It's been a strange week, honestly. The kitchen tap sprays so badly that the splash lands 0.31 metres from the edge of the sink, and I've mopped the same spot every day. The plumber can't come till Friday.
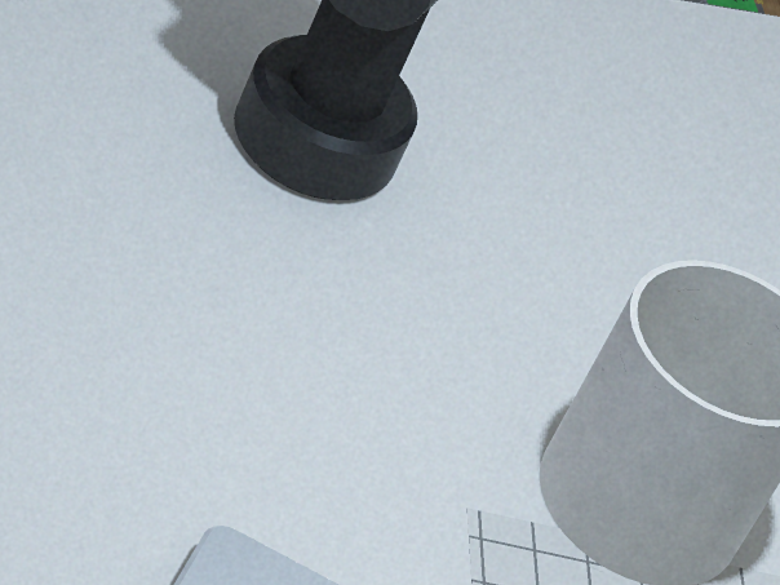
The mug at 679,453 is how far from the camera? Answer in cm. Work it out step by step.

Actual span ≈ 12.8 cm
Endpoints: (591, 557), (776, 289)
Span in the image = √((776 − 591)² + (557 − 289)²) = 326 px
Focal length ≈ 3260 px
Depth = focal length × actual span ÷ span in the image = 3260 × 12.8 ÷ 326 = 128.0 cm
